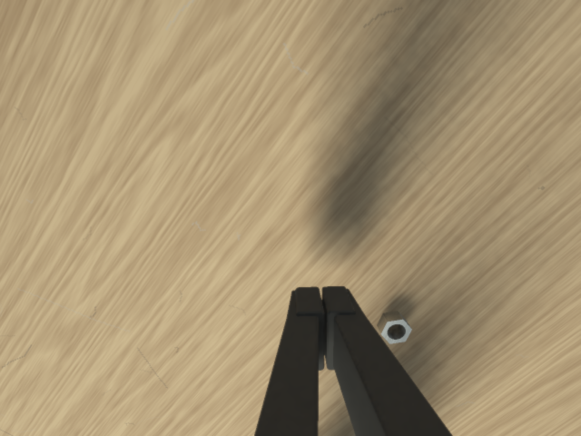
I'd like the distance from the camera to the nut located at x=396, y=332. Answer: 0.13 m.
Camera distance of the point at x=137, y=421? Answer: 0.15 m.
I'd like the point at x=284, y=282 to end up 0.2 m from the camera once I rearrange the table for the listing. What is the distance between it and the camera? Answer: 0.12 m.
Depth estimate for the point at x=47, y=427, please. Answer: 0.15 m.
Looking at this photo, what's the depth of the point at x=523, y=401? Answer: 0.14 m.
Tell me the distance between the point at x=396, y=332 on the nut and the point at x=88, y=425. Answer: 0.19 m.
